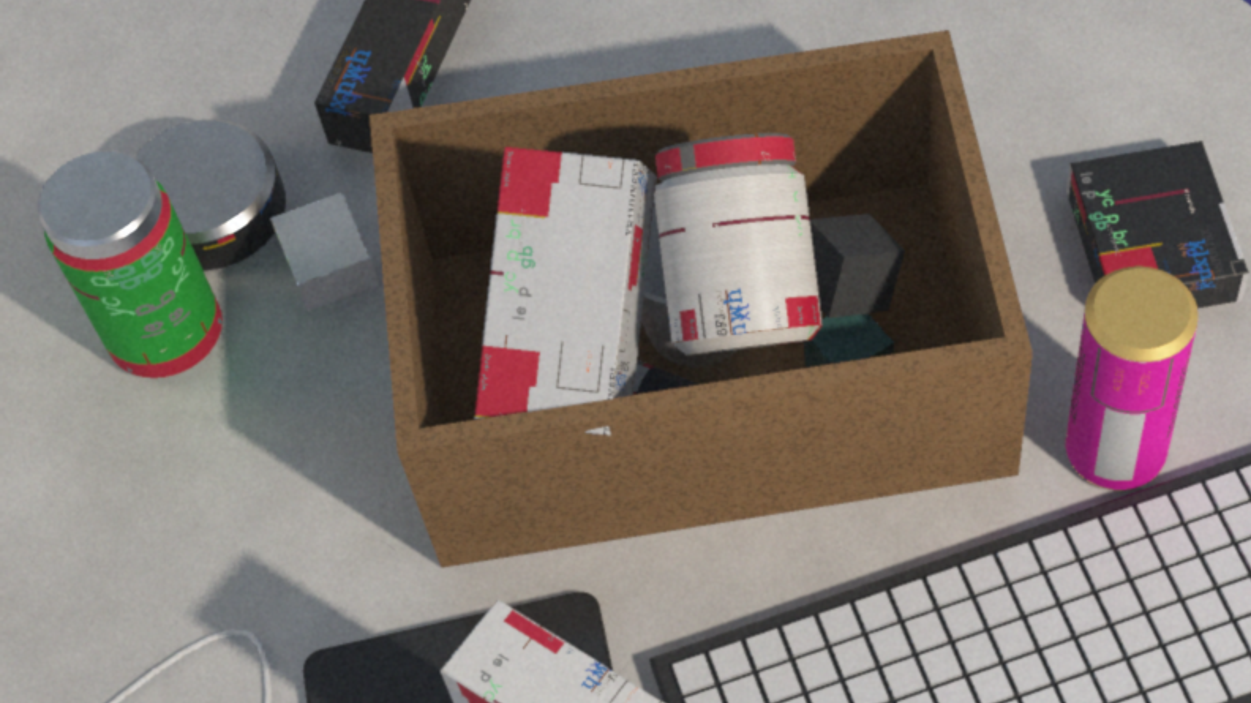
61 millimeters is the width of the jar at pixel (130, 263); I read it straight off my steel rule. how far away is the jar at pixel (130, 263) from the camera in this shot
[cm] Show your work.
Real size = 6.1 cm (your figure)
Opposite edges: (74, 291), (185, 236)
Size in pixels = √((185 - 74)² + (291 - 236)²) = 124 px
Focal length ≈ 2210 px
Distance from the camera = focal length × real size / size in pixels = 2210 × 6.1 / 124 = 108.7 cm
